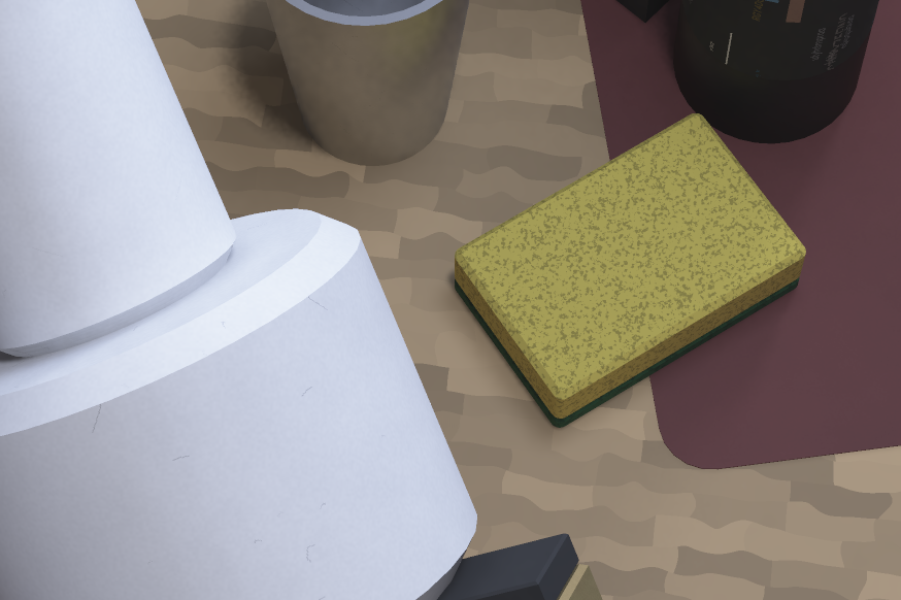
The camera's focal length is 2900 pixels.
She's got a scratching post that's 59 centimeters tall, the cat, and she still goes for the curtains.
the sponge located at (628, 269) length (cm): 9
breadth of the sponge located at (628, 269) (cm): 6
